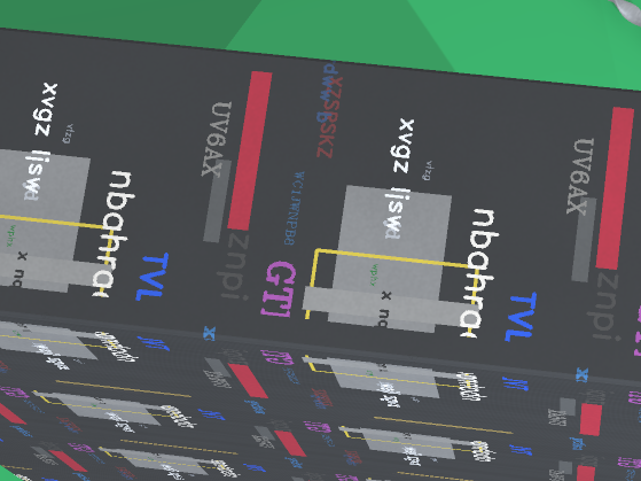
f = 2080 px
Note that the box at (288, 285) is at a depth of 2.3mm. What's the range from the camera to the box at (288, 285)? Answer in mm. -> I think there's been a mix-up: it looks like 370mm, not 2.3mm.
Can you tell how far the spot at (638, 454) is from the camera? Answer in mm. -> Around 420mm.
